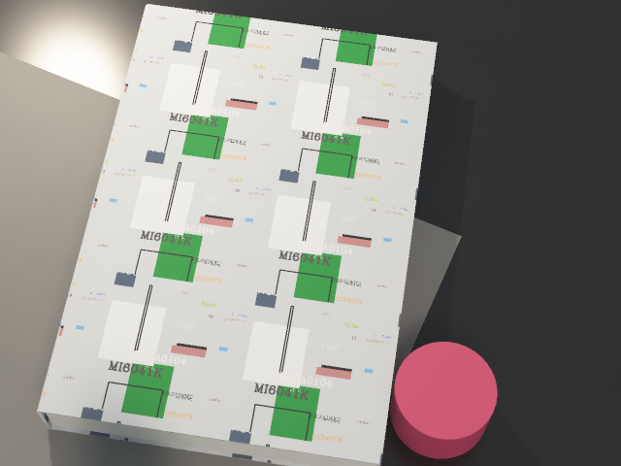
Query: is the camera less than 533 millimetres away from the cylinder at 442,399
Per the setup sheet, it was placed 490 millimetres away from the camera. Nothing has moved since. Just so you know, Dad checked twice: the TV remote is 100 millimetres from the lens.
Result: Yes
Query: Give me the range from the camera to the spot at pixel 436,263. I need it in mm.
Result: Around 547 millimetres
